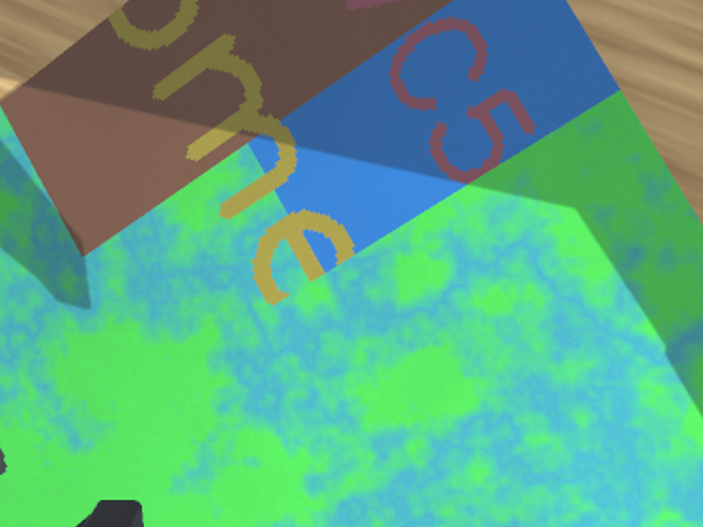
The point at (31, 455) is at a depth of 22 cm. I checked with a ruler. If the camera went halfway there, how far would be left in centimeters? 11 cm
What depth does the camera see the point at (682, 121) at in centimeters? 17.2 cm
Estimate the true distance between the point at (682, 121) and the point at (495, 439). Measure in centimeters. 7.6 cm
